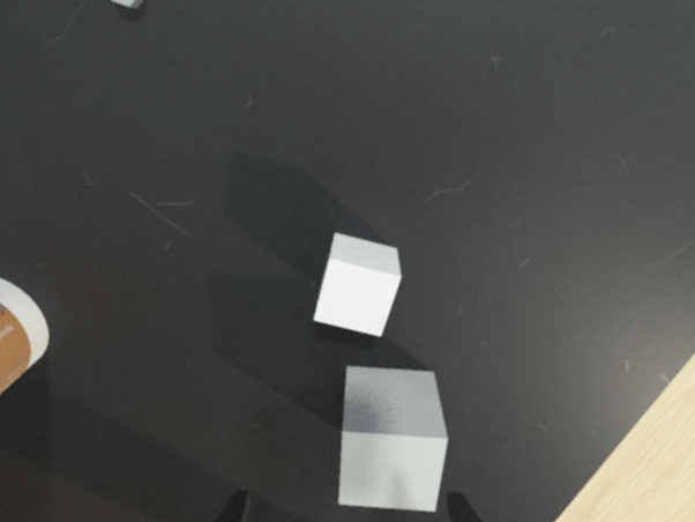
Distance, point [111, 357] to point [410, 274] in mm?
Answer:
~184 millimetres
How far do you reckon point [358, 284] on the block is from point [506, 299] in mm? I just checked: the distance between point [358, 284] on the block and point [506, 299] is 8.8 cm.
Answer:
88 millimetres
